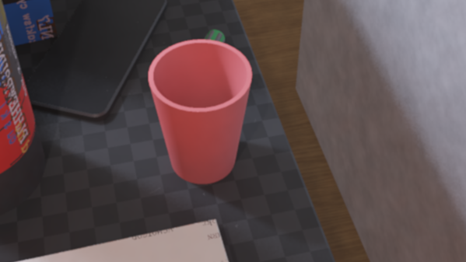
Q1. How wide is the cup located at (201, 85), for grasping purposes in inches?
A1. 2.4

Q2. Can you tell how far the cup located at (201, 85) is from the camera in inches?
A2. 20.2

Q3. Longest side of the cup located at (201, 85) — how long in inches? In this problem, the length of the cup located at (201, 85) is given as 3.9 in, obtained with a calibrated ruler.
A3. 3.9

